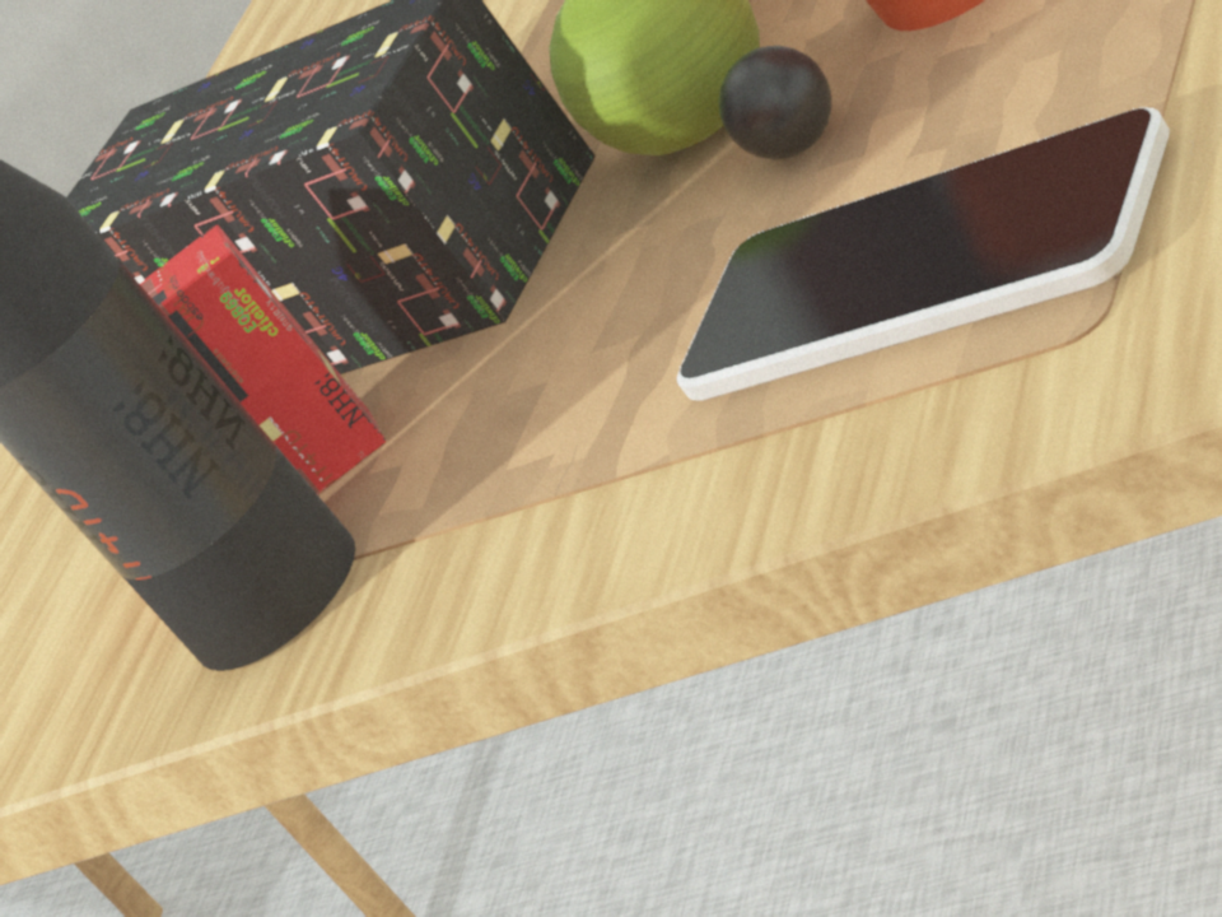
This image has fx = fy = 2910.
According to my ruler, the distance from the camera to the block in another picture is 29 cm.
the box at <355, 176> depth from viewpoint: 91 cm
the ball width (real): 3 cm
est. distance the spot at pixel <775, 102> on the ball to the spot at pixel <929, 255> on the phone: 11 cm
